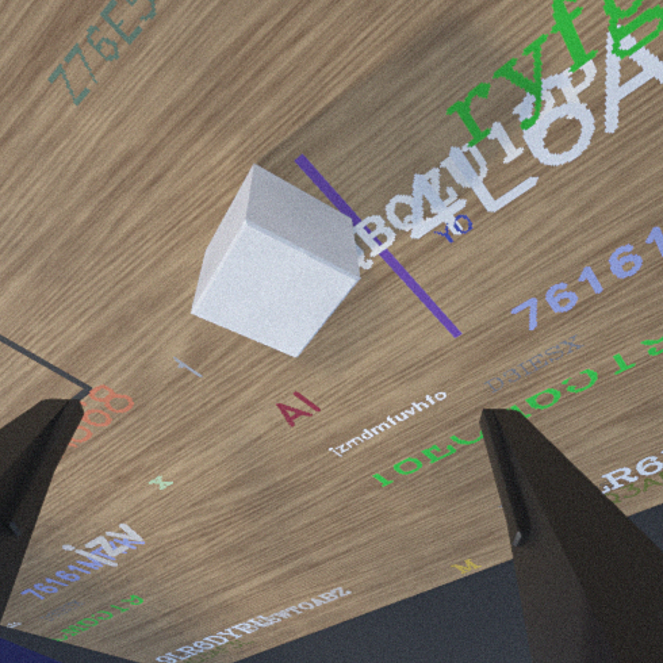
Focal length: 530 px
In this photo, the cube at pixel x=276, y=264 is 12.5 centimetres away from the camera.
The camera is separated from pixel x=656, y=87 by 13.3 centimetres.
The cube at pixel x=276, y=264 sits 12.5 centimetres from the camera.
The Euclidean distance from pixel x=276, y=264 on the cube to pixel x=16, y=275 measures 8.9 centimetres.
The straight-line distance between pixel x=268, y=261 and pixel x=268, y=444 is 11.4 centimetres.
